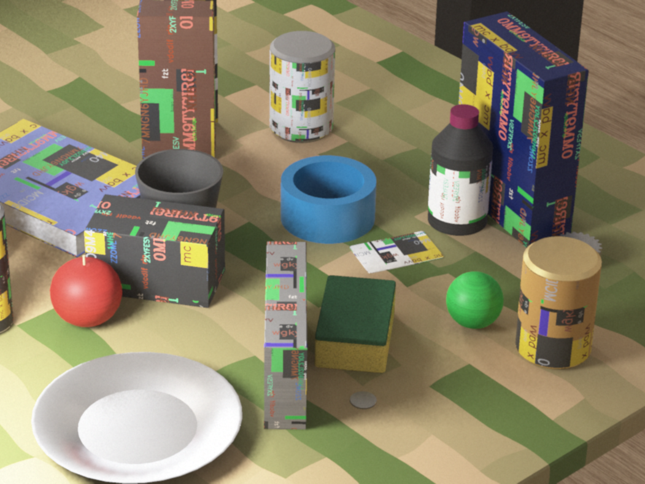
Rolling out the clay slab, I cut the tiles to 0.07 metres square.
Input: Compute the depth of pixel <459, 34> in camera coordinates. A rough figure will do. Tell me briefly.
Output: Roughly 3.4 metres from the viewpoint.
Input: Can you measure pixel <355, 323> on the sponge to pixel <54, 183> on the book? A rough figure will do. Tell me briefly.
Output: My estimate is 0.4 metres.
